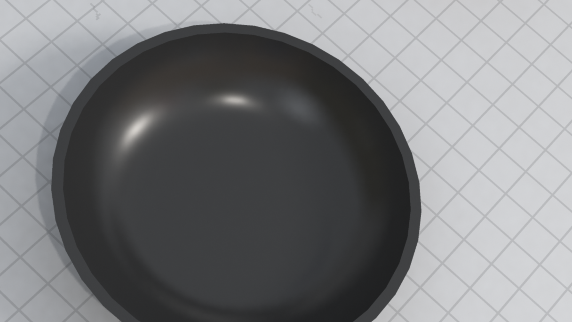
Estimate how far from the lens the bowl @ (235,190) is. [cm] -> 36.6 centimeters
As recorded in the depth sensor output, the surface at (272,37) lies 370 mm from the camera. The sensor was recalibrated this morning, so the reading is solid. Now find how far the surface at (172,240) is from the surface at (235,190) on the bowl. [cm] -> 2.4 centimeters
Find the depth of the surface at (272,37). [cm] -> 37 centimeters
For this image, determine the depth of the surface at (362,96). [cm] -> 36.9 centimeters
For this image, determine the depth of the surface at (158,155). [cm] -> 36.7 centimeters
